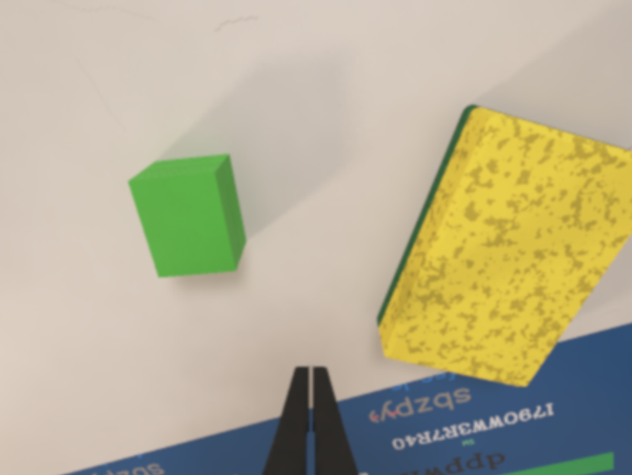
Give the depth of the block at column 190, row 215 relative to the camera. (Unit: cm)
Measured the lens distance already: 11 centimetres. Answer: Using the given value, 11 cm.
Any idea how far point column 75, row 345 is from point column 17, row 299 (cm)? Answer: Straight line: 2.7 cm.
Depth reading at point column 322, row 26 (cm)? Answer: 10.9 cm from the camera.
